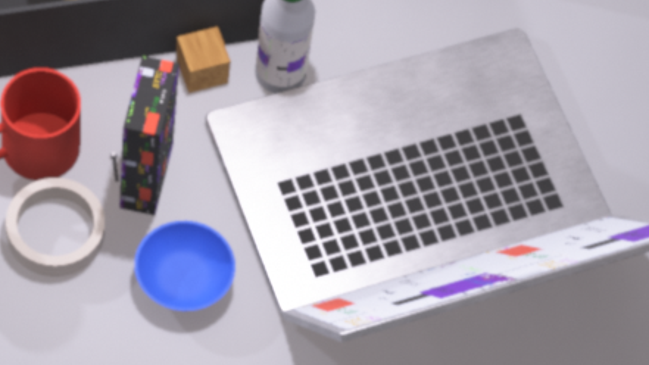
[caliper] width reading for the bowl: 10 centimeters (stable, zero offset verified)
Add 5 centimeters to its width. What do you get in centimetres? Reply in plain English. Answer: That comes to 15 centimeters.
